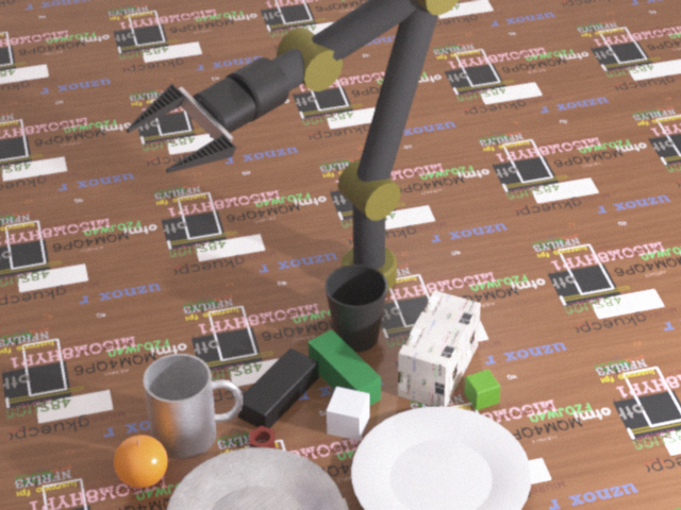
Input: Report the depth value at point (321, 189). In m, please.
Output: 2.41m.
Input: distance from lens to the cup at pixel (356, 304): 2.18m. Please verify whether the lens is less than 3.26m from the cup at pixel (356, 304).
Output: Yes.
